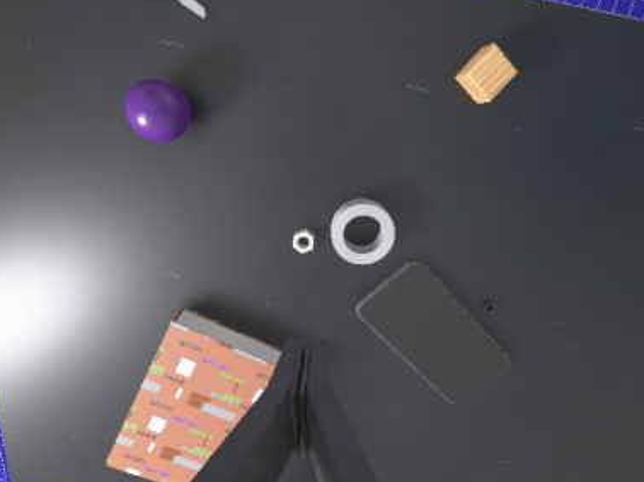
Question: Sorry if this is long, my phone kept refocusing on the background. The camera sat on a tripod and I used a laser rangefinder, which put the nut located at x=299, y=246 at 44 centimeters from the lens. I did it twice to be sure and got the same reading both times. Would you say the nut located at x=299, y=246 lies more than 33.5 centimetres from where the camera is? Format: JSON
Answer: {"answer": true}

